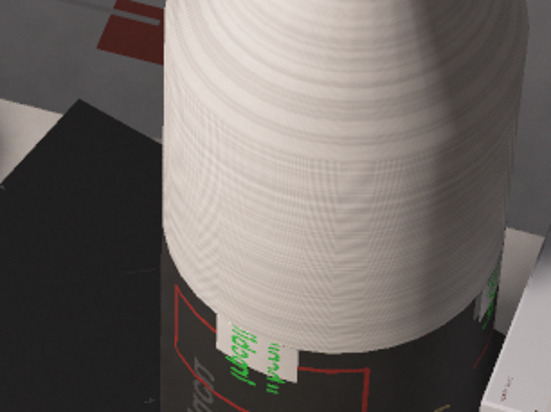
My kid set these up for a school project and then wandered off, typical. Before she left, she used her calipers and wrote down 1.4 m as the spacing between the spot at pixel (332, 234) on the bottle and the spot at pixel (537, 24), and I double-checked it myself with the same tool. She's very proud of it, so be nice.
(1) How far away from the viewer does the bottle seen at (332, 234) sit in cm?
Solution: Around 103.1 centimeters
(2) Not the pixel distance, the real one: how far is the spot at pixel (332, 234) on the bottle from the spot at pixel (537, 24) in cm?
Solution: 140 centimeters
